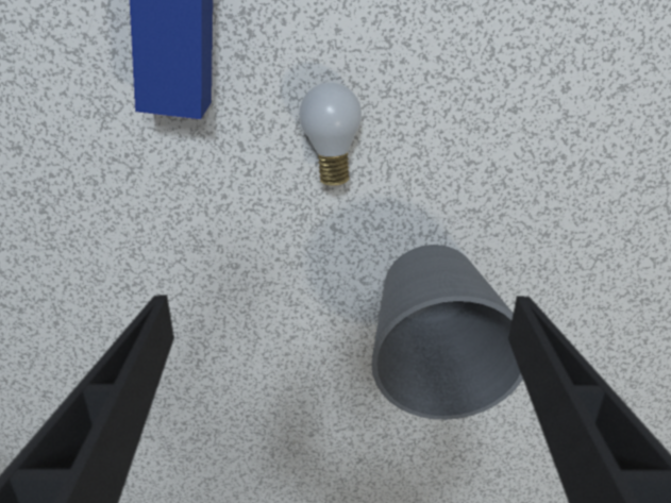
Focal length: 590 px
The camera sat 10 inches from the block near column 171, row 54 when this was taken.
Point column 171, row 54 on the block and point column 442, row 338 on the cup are 8.3 inches apart.
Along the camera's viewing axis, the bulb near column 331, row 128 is 10.6 inches out.
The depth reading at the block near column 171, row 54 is 10 inches.
